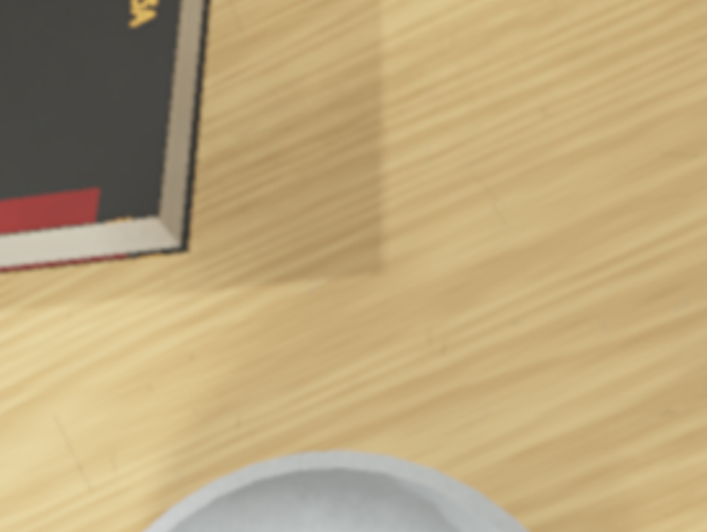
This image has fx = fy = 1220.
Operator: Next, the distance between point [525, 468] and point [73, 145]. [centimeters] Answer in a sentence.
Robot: It's about 12.5 cm.
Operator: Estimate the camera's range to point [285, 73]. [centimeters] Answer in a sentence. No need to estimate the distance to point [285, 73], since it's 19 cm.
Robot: The answer is 19 cm.
